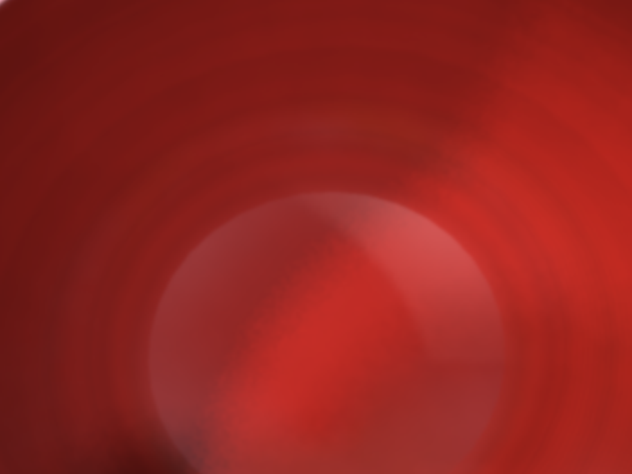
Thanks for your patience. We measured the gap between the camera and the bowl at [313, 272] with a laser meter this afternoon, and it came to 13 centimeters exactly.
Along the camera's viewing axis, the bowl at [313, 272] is 13 centimeters out.
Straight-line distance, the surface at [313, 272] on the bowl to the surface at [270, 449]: 3.1 centimeters.
